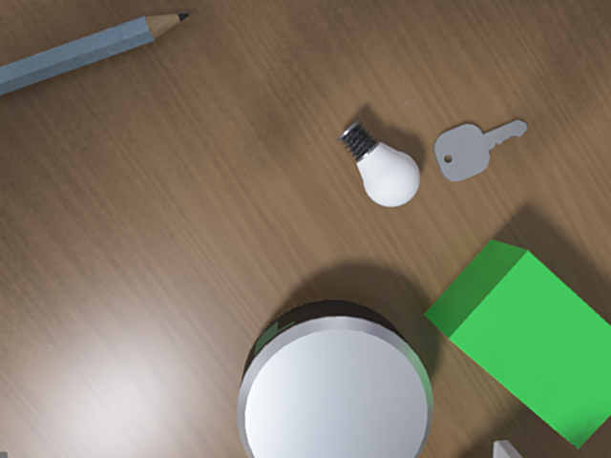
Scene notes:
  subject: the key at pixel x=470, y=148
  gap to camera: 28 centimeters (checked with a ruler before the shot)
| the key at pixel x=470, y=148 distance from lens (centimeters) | 28 |
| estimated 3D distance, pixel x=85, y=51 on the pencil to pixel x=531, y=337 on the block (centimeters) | 30.3 |
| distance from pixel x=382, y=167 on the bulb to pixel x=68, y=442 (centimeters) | 27.1 |
